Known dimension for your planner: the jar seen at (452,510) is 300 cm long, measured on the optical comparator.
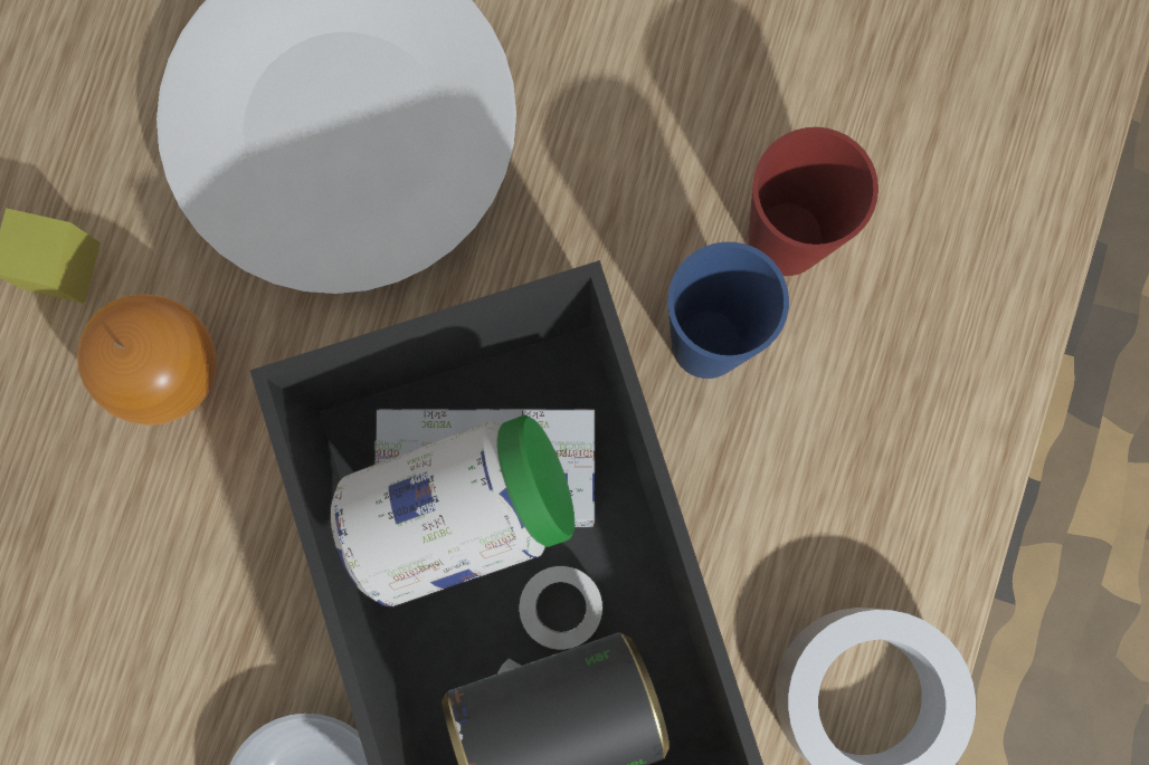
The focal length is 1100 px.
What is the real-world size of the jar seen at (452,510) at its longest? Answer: I think there's been a mix-up: it looks like 12.4 cm, not 300 cm.
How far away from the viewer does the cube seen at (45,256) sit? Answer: 68.5 cm.
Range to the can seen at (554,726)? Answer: 57.6 cm.
